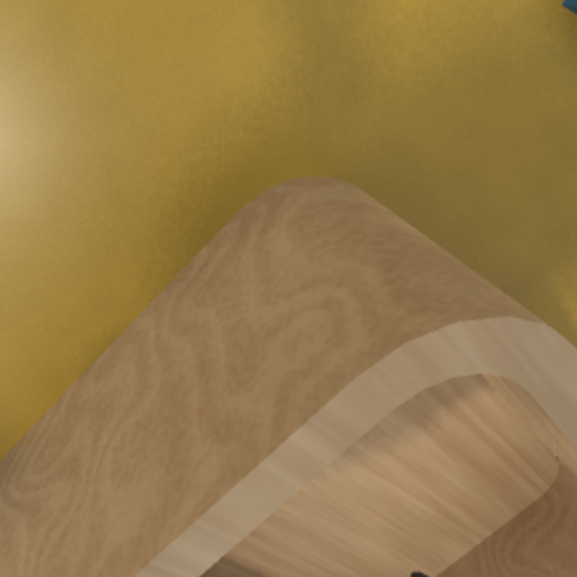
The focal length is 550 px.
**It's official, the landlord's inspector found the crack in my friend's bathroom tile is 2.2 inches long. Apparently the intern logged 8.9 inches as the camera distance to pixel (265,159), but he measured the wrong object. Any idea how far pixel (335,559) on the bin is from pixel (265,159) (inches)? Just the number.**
5.1

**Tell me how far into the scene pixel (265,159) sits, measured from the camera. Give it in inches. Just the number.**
4.4

